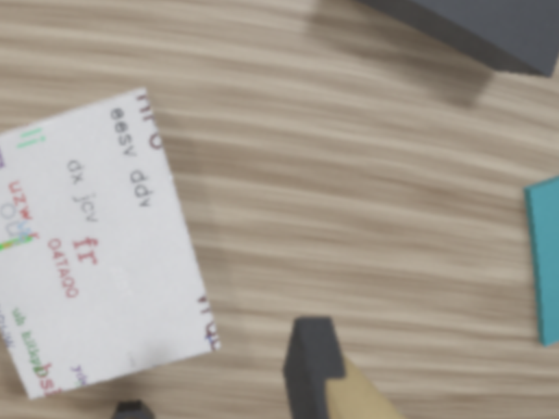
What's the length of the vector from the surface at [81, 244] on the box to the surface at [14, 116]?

approx. 4.2 cm

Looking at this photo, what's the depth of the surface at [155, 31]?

approx. 16.4 cm

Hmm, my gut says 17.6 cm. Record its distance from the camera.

approx. 16.4 cm

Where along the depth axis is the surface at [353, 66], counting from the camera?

approx. 17.8 cm

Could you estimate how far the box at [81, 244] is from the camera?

approx. 15.4 cm

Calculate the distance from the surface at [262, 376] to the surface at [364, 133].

approx. 8.2 cm

